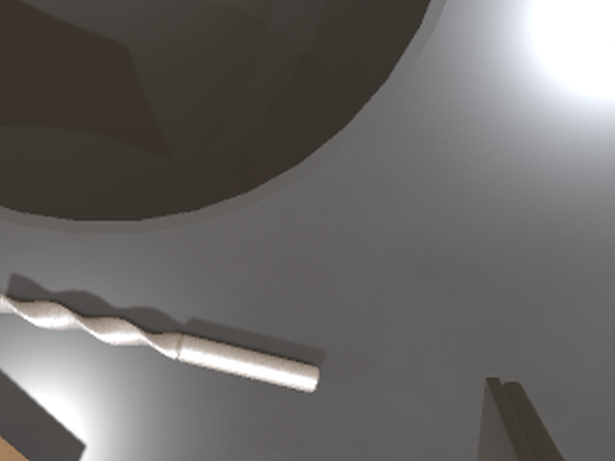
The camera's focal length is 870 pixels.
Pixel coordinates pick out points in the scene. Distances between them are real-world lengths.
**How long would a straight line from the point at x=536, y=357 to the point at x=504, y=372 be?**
1.1 centimetres

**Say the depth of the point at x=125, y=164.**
20.4 centimetres

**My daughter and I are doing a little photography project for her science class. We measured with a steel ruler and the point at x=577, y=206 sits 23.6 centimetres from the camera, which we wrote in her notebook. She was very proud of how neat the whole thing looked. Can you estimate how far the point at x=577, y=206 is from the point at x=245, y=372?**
10.1 centimetres

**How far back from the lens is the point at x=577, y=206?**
23.6 centimetres

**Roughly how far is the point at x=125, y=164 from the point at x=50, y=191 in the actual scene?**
1.8 centimetres

